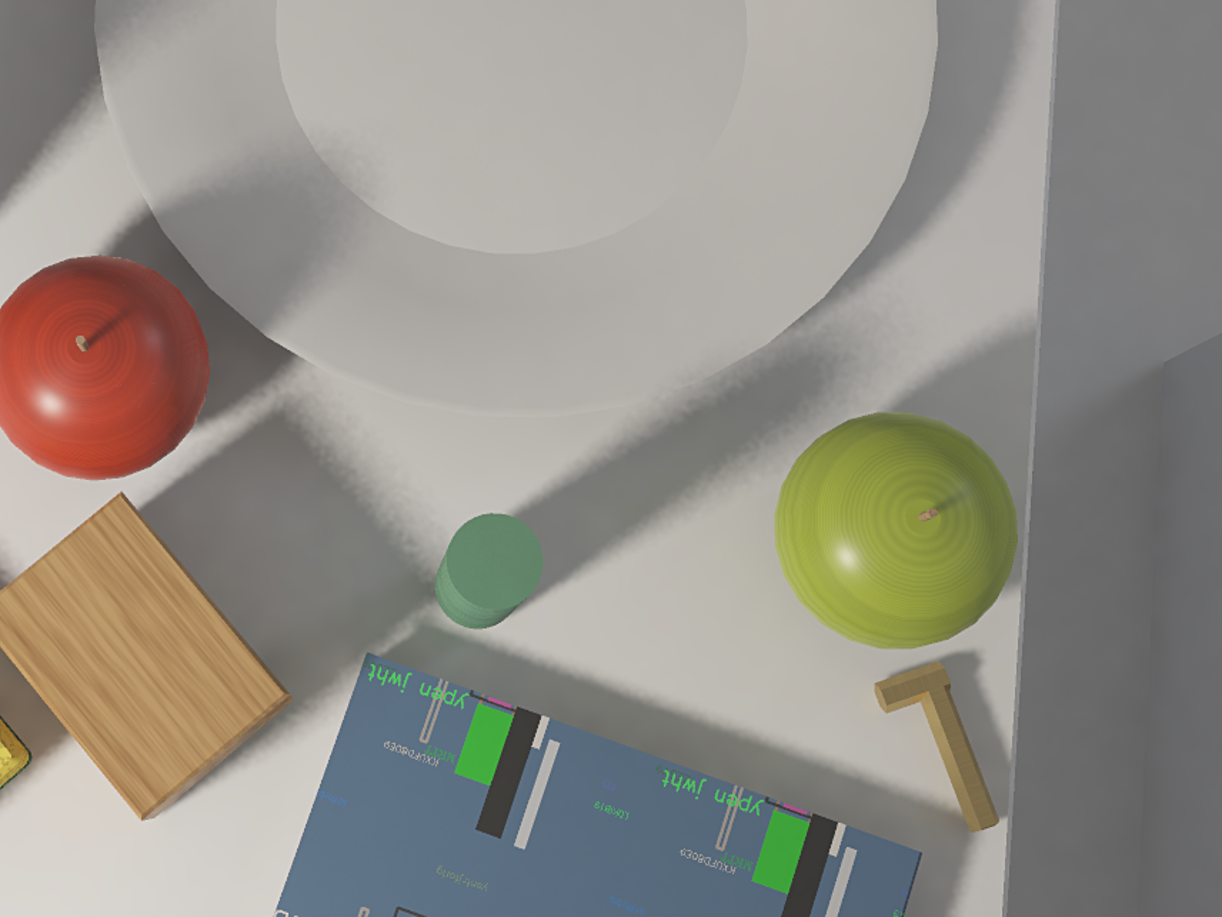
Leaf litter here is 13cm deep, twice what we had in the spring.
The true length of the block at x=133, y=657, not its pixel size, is 7.5cm.
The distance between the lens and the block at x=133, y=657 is 59.4cm.
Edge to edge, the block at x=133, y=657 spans 5.3cm.
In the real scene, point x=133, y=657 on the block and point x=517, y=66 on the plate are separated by 22.1cm, point to point.
